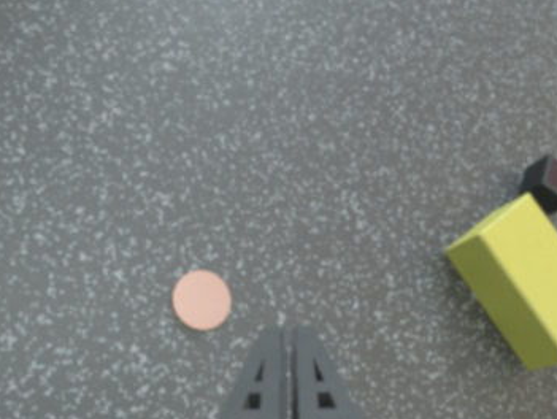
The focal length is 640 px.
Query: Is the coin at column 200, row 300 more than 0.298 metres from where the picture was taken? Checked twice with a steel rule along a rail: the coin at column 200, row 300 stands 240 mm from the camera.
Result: No
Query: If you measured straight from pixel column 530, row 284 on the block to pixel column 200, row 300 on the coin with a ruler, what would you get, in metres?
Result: 0.141 metres
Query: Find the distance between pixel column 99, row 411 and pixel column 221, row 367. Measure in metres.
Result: 0.045 metres
